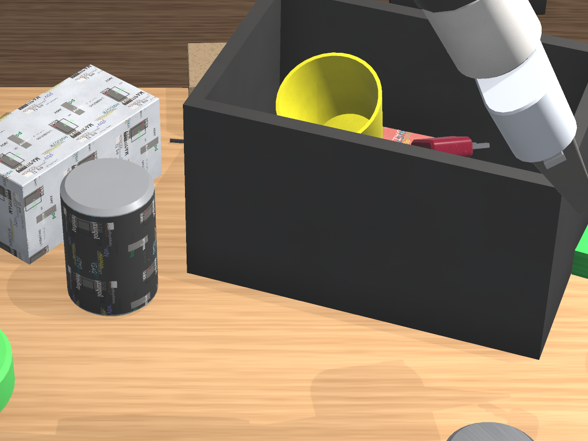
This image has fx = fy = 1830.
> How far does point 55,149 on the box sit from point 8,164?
42mm
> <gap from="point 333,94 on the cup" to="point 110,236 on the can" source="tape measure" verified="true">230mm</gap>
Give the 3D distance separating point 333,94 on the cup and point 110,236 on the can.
230mm
